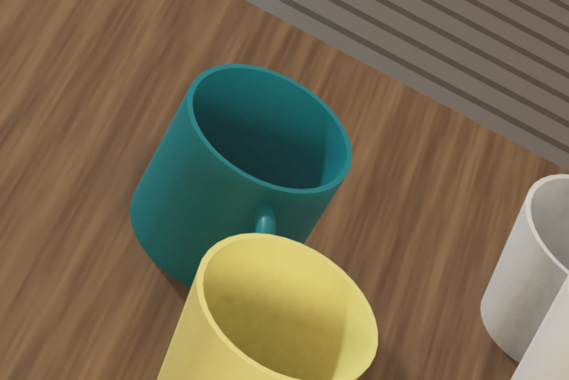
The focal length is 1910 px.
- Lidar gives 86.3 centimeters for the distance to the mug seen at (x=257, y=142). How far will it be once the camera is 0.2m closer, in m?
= 0.663
